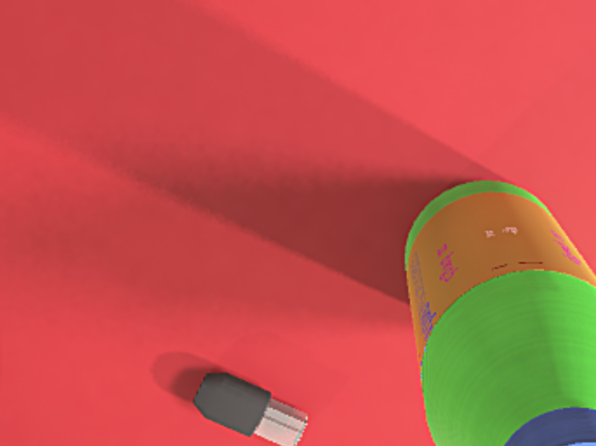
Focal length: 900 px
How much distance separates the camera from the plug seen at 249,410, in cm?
~30.8cm
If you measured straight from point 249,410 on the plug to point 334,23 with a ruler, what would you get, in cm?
~13.1cm
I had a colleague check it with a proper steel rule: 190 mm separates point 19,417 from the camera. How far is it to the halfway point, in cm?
9.5cm
